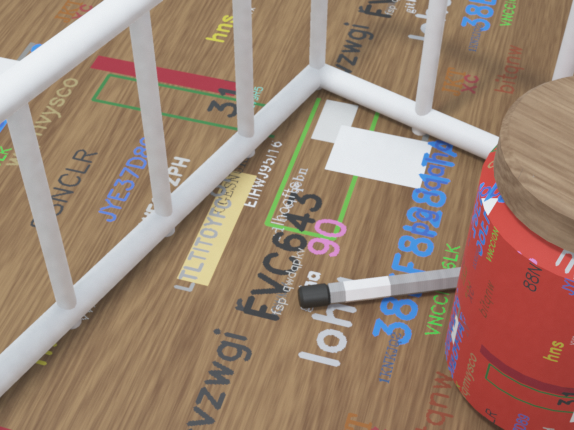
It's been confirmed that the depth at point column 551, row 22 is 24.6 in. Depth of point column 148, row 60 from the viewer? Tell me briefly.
16.4 in from the camera.
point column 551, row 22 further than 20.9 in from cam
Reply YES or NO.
YES.
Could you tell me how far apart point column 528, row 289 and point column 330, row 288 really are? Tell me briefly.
I get 5.1 in.
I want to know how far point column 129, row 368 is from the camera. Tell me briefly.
Depth: 17.5 in.
